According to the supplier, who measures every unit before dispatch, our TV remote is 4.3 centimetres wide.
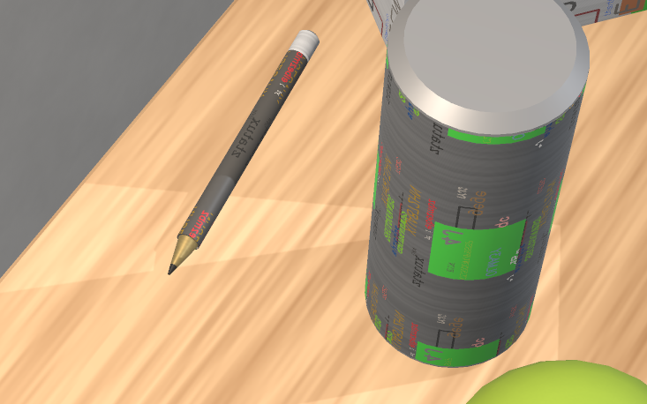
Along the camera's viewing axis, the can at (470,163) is 50.4 centimetres out.
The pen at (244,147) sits 63.6 centimetres from the camera.
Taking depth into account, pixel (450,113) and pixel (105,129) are 87.5 centimetres apart.
